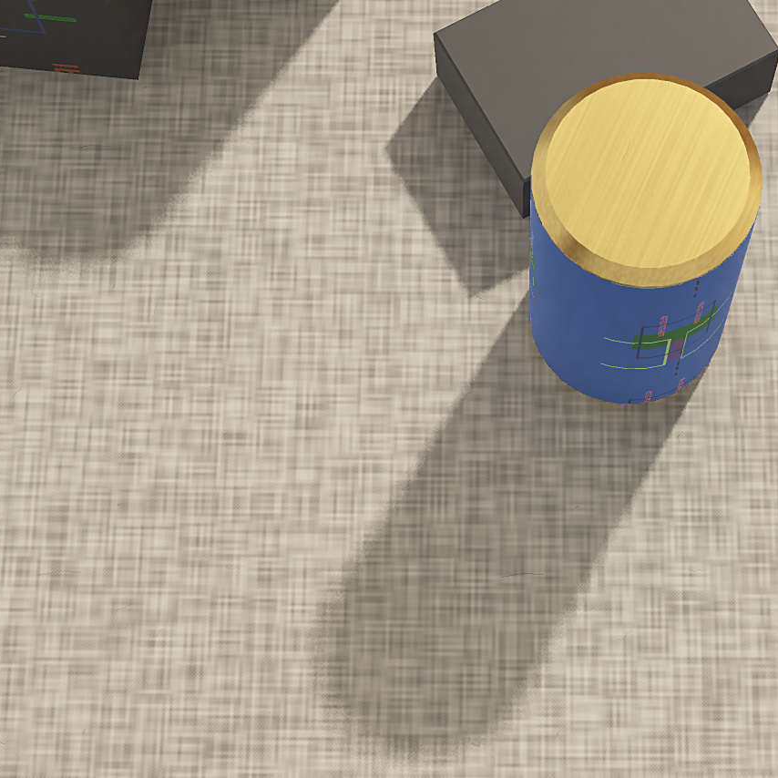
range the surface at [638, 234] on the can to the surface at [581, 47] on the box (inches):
5.4
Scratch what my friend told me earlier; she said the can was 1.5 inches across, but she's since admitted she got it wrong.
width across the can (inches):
2.5
